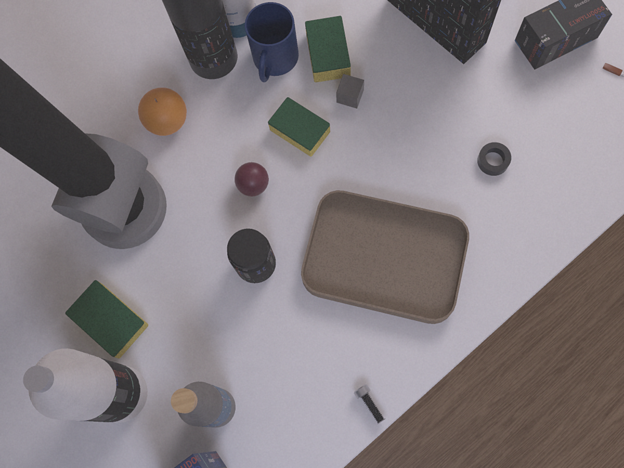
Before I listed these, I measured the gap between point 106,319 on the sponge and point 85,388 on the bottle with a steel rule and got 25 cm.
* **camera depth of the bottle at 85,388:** 87 cm
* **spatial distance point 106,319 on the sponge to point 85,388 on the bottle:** 25 cm
